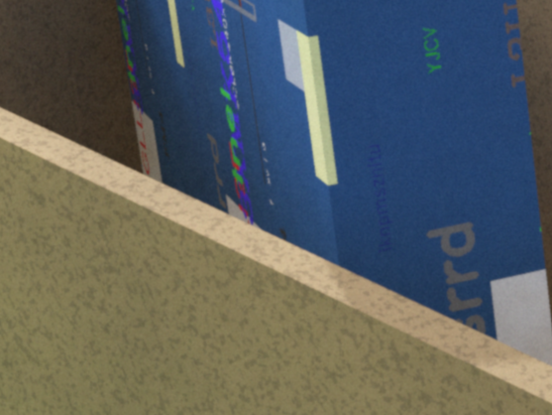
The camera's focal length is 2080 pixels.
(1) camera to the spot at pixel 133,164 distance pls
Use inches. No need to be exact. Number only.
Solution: 34
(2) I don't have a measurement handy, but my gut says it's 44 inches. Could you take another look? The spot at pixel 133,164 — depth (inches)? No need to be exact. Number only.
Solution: 34
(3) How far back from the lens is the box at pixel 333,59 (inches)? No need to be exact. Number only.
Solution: 21
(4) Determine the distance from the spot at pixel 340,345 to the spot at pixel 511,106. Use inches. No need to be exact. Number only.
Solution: 3
